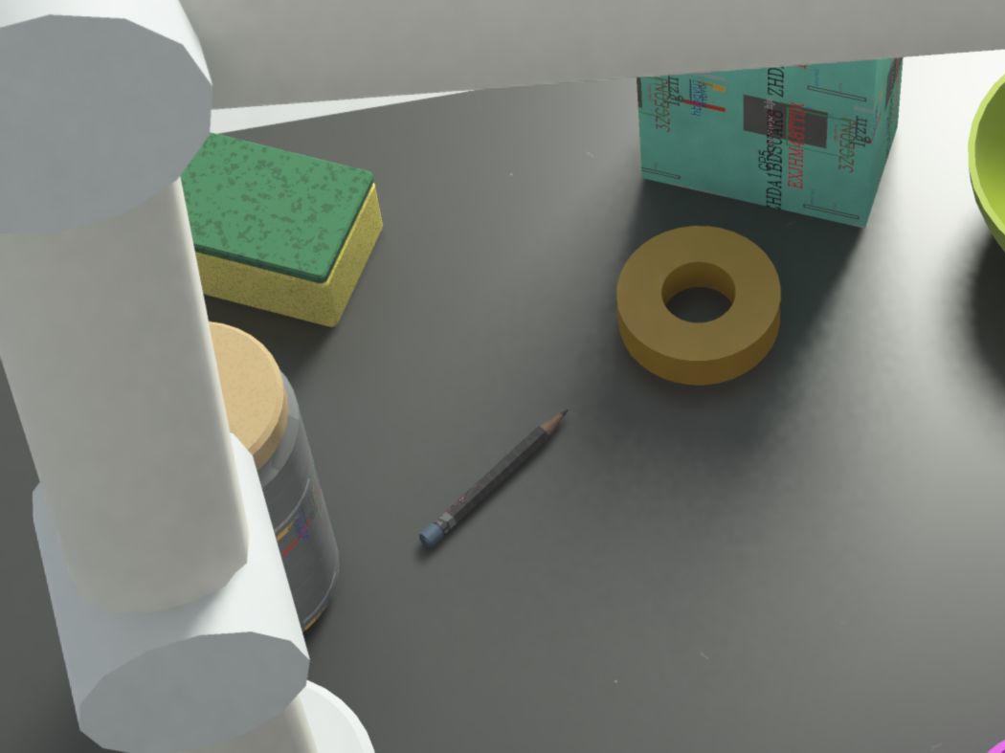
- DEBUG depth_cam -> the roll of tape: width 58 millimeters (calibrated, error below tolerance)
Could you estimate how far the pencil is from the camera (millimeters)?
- 892 millimeters
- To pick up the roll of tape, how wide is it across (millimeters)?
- 58 millimeters
